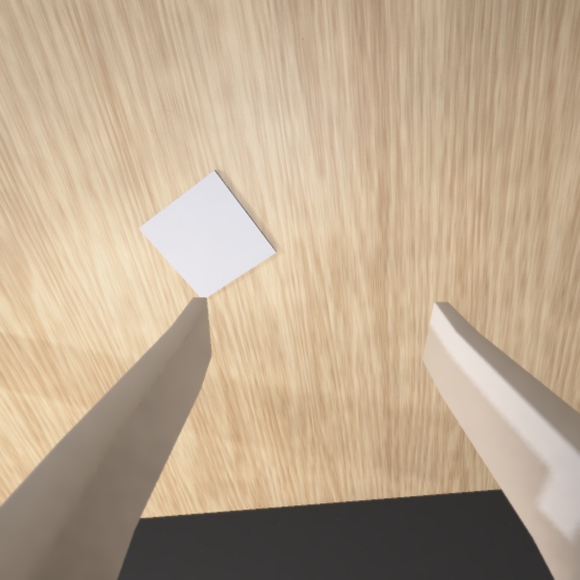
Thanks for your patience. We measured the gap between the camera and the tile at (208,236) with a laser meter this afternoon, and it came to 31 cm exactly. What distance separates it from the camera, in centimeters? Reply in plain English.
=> That's given as 31 cm.
